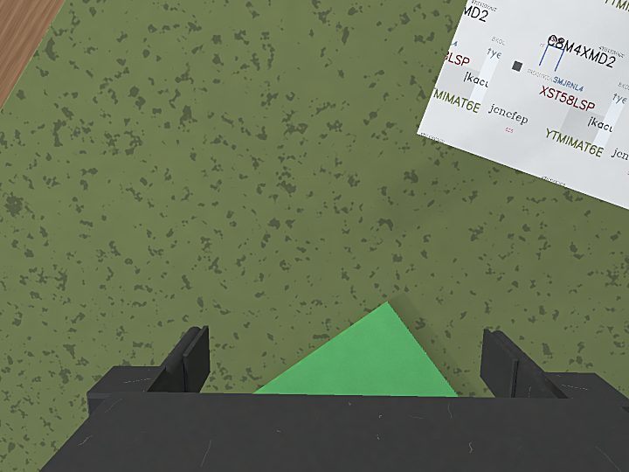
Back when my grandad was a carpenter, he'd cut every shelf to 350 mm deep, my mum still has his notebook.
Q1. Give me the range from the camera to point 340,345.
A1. 202 mm.

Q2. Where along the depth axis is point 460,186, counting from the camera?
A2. 191 mm.

